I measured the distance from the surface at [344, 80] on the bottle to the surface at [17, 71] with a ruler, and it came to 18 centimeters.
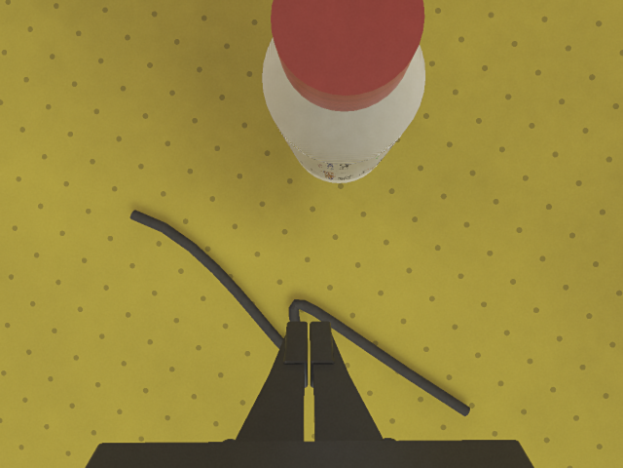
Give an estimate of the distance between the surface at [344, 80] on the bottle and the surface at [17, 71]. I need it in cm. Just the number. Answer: 18
